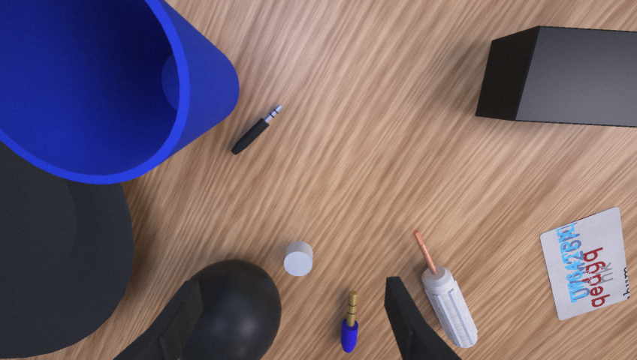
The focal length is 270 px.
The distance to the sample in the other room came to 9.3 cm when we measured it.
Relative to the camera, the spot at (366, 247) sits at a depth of 19 cm.
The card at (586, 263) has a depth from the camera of 20 cm.
